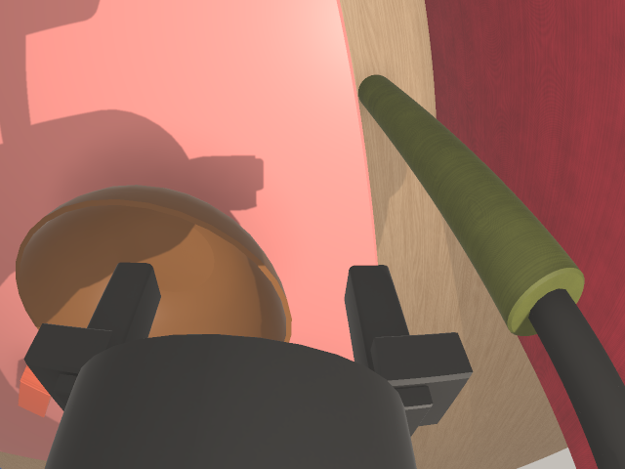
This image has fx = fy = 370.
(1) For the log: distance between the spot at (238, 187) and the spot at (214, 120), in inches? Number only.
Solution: 1.8
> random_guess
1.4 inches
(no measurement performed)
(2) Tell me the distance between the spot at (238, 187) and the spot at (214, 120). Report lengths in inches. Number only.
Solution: 1.8
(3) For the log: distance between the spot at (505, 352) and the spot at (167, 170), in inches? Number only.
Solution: 74
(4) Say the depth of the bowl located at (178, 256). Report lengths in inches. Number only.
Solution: 9.6
